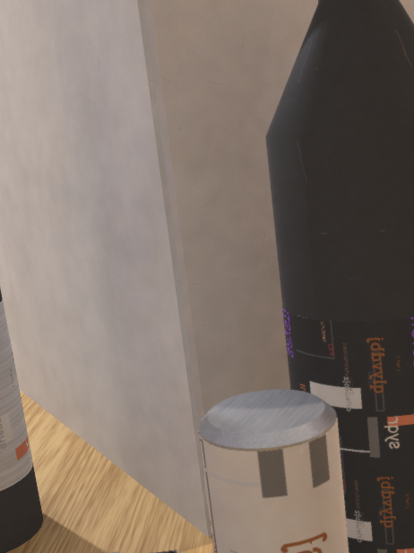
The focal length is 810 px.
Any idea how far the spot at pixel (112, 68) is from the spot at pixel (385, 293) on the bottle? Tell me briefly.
About 222mm apart.

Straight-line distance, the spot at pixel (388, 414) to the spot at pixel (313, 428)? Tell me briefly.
roughly 65mm

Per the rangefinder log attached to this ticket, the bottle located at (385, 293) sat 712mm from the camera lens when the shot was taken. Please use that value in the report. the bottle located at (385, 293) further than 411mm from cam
Yes

